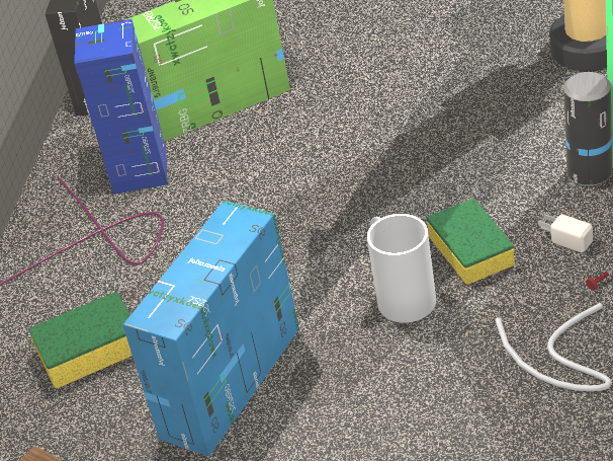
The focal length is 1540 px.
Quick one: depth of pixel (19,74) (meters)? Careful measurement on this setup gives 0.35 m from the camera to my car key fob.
2.29 m

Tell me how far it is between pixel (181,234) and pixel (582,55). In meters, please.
0.56 m

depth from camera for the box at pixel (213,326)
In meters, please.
1.55 m

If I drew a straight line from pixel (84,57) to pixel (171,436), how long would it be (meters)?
0.48 m

